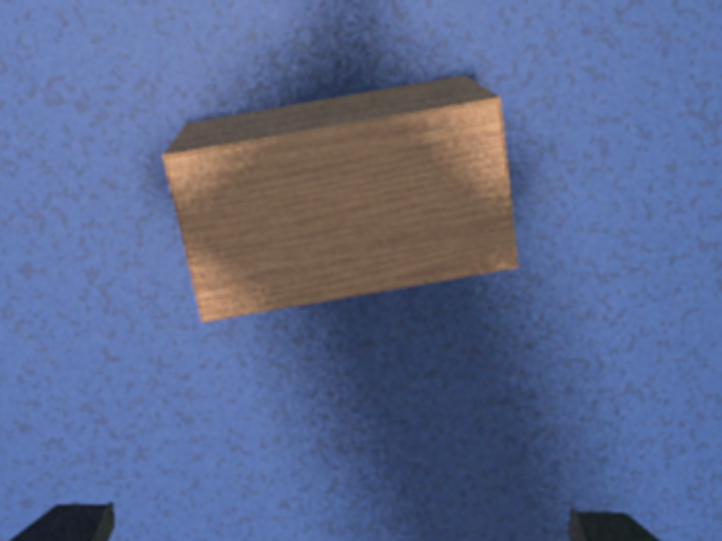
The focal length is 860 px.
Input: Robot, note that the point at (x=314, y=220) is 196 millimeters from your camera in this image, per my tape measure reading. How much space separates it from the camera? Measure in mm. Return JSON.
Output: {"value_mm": 196}
